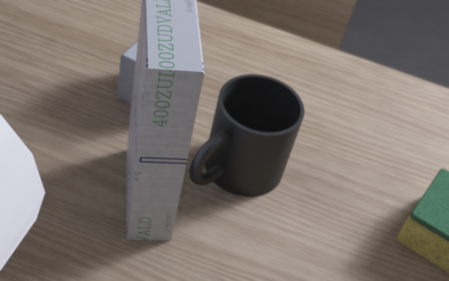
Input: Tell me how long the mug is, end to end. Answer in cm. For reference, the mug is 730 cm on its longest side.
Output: I think there's been a mix-up: it looks like 10.2 cm, not 730 cm.
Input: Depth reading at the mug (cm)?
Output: 53.3 cm
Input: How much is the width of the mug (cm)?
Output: 6.8 cm
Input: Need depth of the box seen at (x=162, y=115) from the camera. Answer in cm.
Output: 42.9 cm
